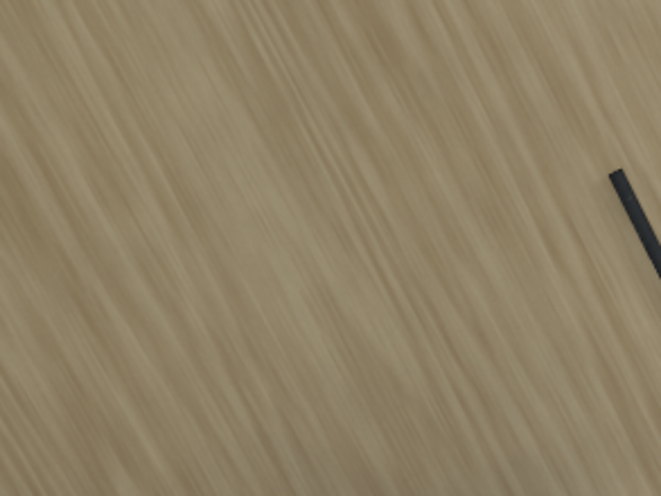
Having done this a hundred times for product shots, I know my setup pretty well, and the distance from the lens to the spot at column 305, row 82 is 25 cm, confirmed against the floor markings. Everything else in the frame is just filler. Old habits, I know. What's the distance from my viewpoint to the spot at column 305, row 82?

Based on your figure, 25 cm.

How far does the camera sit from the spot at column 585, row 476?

The depth is 25.4 cm.

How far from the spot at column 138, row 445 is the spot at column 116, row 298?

It comes to 3.9 cm.

